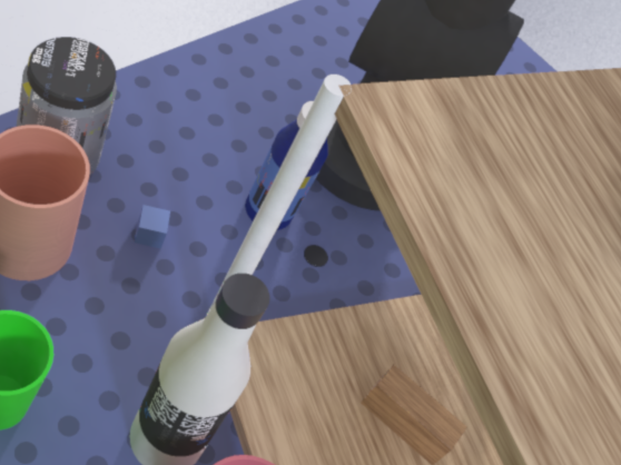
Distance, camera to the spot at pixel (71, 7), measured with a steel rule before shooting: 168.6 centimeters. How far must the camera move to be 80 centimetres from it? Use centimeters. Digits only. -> 88.6
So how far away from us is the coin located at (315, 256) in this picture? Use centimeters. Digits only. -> 79.3
